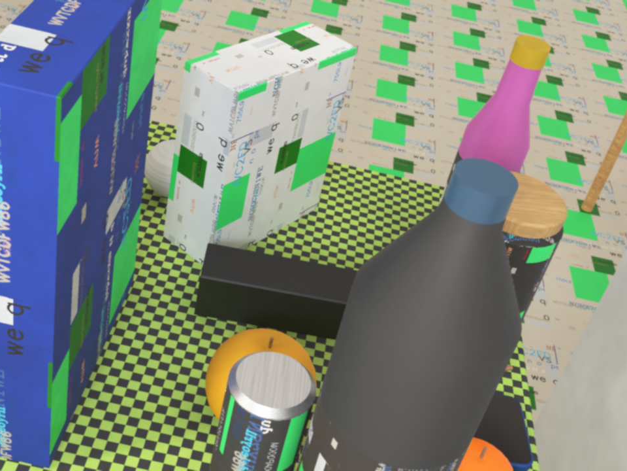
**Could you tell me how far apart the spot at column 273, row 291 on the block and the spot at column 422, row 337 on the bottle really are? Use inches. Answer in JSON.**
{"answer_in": 12.7}

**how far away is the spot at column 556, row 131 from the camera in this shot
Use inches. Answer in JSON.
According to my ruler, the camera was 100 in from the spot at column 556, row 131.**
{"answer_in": 100}

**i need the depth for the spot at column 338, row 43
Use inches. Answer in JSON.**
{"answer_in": 30.8}

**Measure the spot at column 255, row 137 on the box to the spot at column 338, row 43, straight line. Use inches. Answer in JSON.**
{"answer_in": 4.9}

